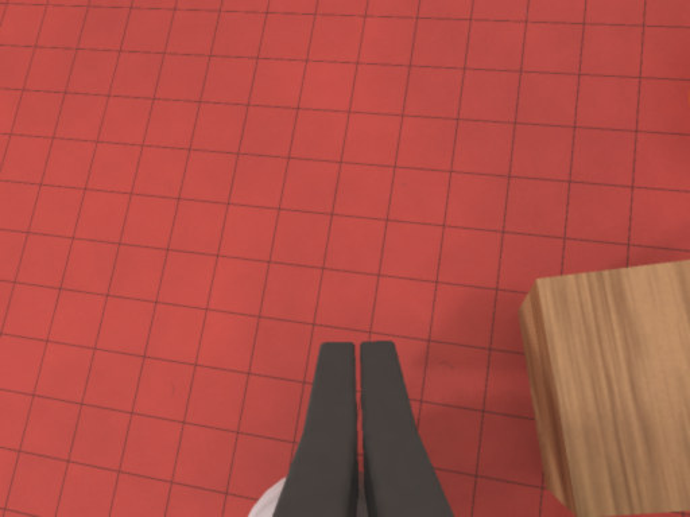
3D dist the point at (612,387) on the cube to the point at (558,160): 7.2 centimeters
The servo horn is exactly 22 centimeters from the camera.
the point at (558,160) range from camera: 16.3 centimeters
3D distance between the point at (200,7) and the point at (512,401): 14.7 centimeters
